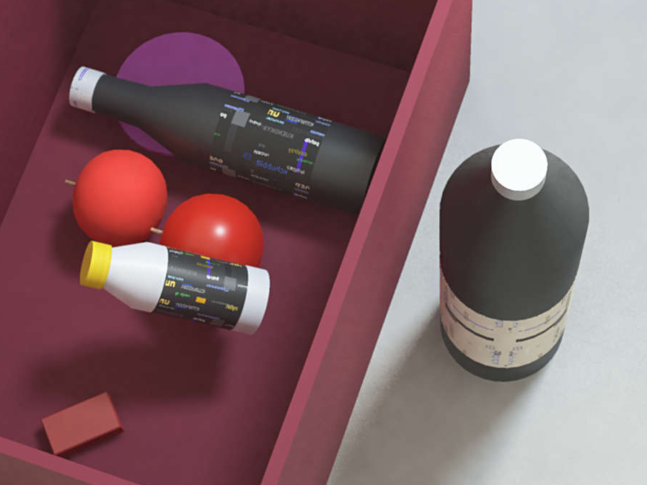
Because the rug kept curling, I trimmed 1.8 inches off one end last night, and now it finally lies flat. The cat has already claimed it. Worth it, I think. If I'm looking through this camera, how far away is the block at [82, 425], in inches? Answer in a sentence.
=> The block at [82, 425] has a depth from the camera of 49.1 inches.
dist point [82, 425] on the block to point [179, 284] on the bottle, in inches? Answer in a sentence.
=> The Euclidean distance from point [82, 425] on the block to point [179, 284] on the bottle measures 5.7 inches.
